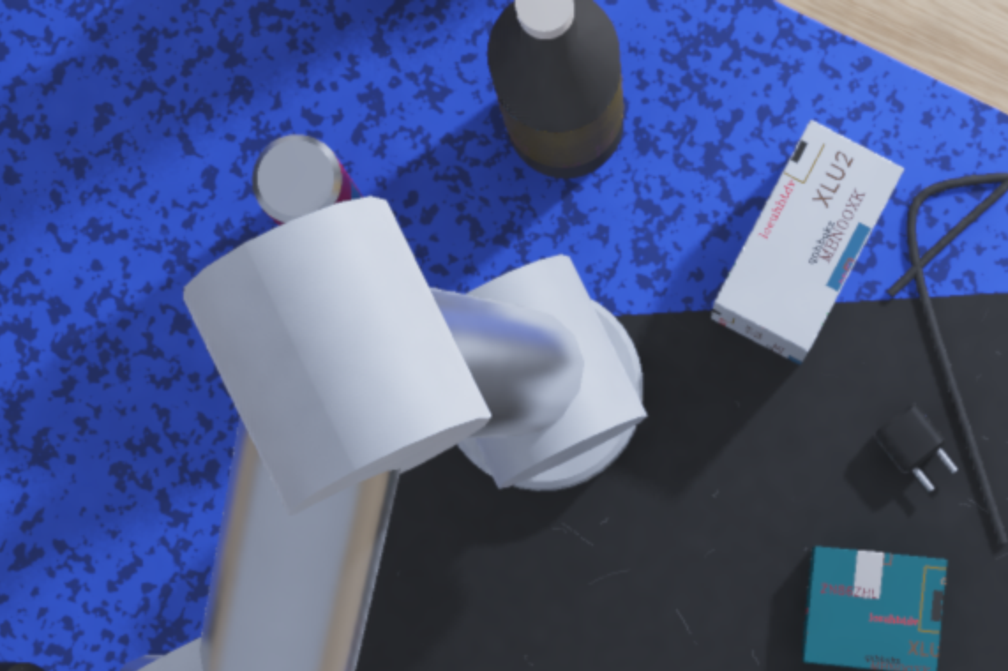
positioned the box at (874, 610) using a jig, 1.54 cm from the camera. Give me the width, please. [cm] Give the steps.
1.54 cm can't be right, so I'll go by the picture.
Depth ≈ 153.7 cm
Edge pixels: (808, 604), (939, 617)
Apparent span = √((939 − 808)² + (617 − 604)²) = 132 px
Focal length ≈ 2450 px
Physical span = depth × apparent span ÷ focal length = 153.7 × 132 ÷ 2450 = 8.3 cm
